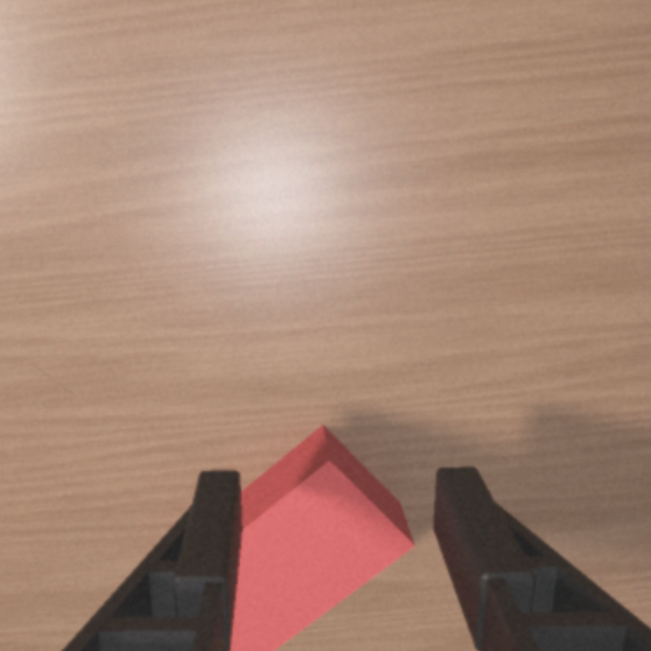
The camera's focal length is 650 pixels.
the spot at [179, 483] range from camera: 191 mm
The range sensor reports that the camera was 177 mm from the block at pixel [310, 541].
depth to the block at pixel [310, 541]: 177 mm
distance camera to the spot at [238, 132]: 162 mm
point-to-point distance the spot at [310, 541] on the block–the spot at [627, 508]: 102 mm
